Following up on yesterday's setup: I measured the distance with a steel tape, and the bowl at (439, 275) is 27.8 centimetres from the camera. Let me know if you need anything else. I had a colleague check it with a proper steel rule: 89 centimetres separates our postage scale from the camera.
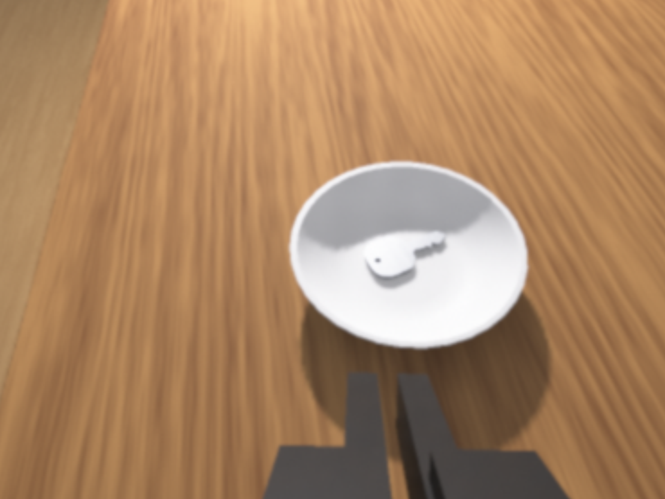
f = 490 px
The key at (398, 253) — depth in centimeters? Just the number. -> 28.4
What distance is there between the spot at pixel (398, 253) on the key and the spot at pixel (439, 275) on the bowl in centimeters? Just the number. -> 2.7
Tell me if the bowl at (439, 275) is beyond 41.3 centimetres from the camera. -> No
